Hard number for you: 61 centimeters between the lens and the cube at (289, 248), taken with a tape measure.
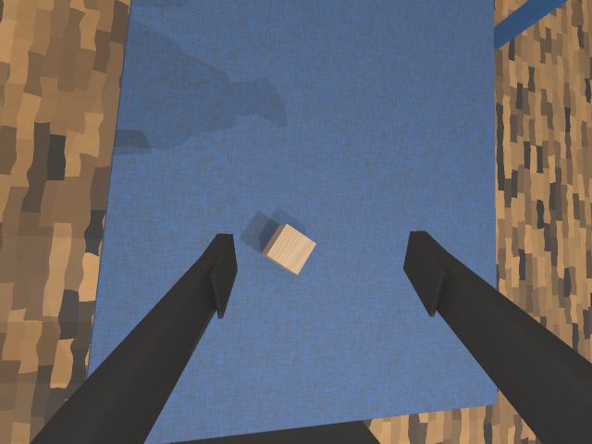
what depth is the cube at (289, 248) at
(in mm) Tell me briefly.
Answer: The distance between the lens and the cube at (289, 248) is 610 mm.
